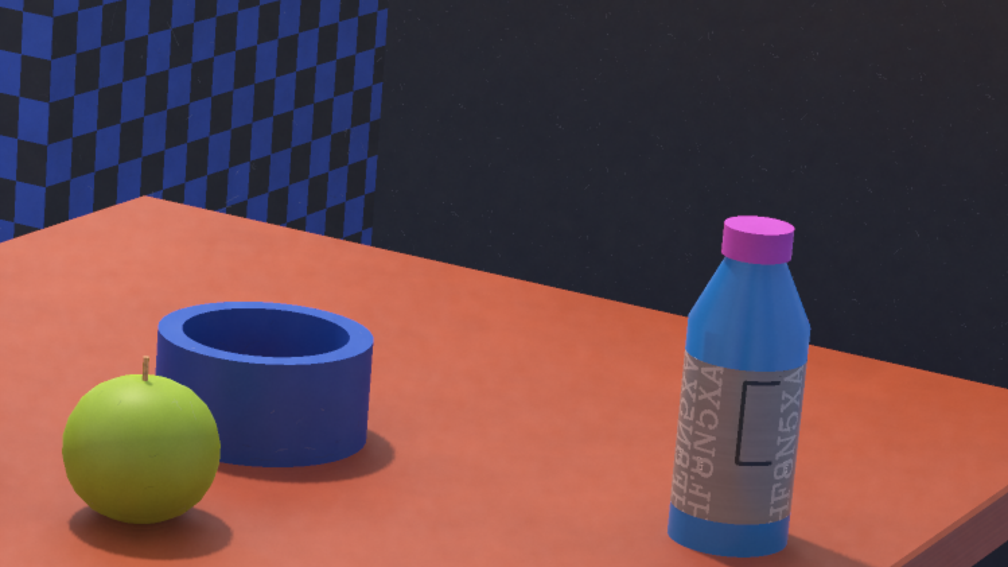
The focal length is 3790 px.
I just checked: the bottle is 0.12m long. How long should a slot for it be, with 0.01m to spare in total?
0.13m

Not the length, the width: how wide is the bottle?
0.04m

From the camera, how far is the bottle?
1.32m

